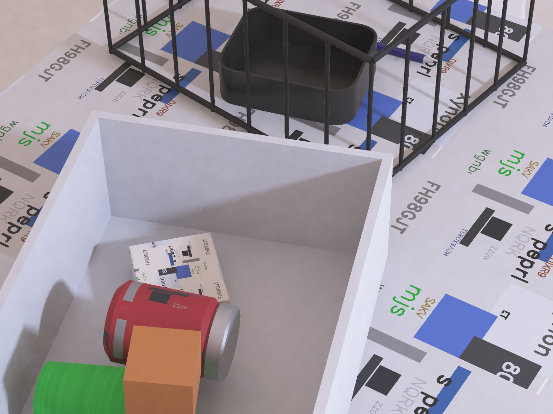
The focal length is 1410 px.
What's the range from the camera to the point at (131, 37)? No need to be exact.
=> About 146 centimetres
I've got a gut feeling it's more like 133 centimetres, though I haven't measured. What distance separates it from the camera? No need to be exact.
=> About 146 centimetres
